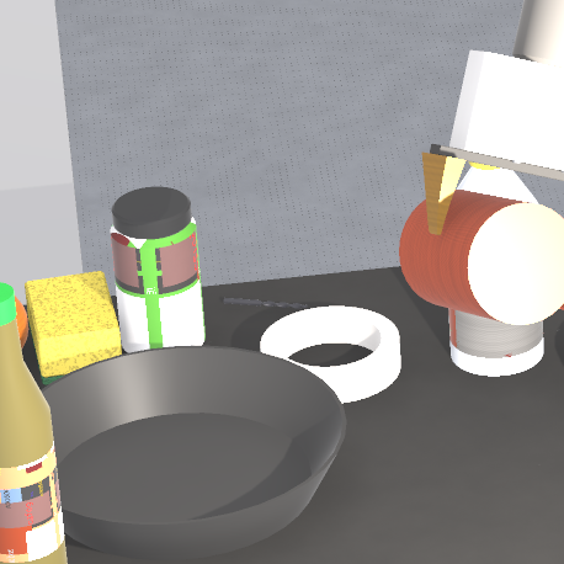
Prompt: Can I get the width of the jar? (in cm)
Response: 6 cm

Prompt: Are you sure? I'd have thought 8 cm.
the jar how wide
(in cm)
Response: 6 cm

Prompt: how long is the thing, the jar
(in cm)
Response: 12 cm

